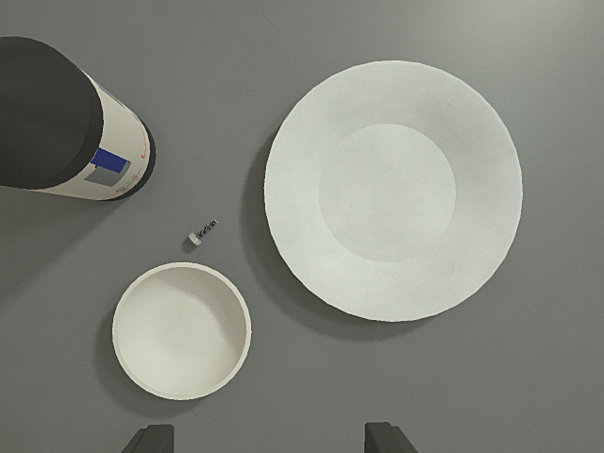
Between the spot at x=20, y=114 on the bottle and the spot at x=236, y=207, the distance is 14.9 centimeters.
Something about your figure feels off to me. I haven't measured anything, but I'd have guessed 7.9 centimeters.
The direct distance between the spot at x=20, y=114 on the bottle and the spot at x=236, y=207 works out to 14.9 centimeters.
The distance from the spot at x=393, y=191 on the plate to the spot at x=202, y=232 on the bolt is 13.4 centimeters.
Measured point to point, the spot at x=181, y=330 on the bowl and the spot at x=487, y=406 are 22.2 centimeters apart.
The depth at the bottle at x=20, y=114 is 15.5 centimeters.
